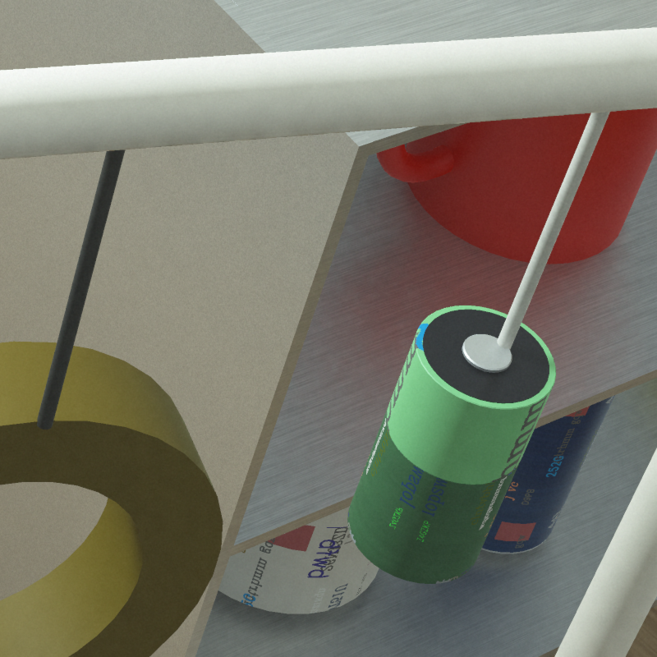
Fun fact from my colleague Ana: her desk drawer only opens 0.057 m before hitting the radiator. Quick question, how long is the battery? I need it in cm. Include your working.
Depth ≈ 63.4 cm
Edges: (390, 574), (505, 313)
Size in pixels = √((505 − 390)² + (574 − 313)²) = 285 px
Focal length ≈ 2720 px
Real size = depth × size in pixels ÷ focal length = 63.4 × 285 ÷ 2720 = 6.6 cm
